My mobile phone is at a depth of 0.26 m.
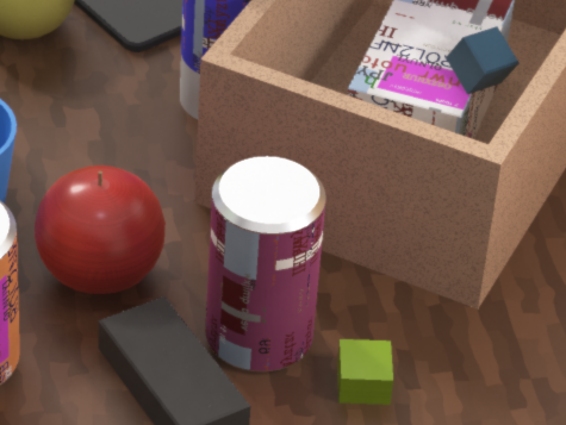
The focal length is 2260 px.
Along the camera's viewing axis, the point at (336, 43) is 1.6 m out.
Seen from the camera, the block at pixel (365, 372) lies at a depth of 1.35 m.
